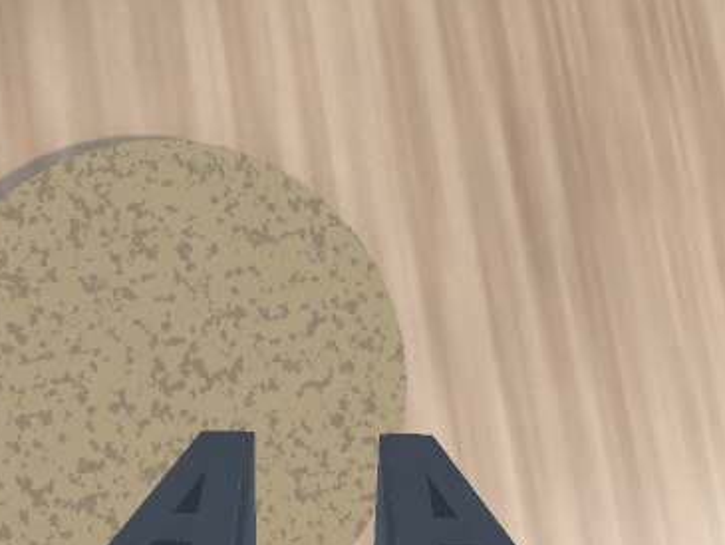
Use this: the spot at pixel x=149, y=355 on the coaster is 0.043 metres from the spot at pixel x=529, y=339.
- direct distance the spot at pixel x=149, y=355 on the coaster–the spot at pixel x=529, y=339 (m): 0.043
